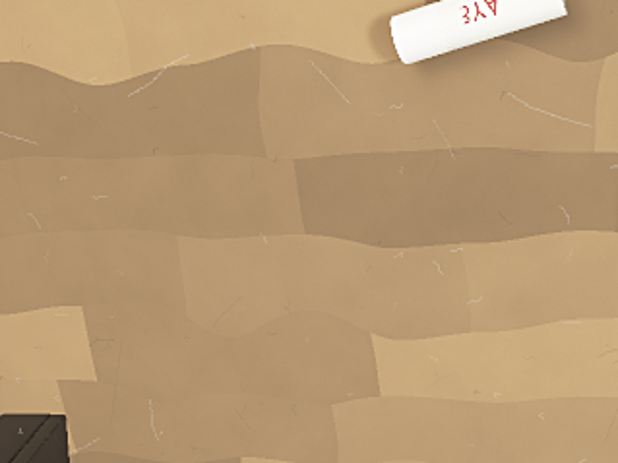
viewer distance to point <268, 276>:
46.5 centimeters
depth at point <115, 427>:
53 centimeters
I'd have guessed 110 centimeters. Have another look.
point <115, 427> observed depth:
53 centimeters
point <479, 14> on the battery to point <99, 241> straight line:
23 centimeters
